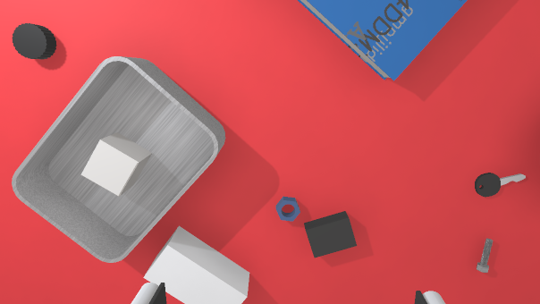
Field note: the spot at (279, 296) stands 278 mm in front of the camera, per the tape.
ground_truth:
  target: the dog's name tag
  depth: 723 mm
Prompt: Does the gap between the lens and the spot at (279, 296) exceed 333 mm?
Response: No

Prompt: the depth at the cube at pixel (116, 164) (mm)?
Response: The camera is 223 mm from the cube at pixel (116, 164).

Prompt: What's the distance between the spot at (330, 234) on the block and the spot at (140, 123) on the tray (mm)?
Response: 154 mm

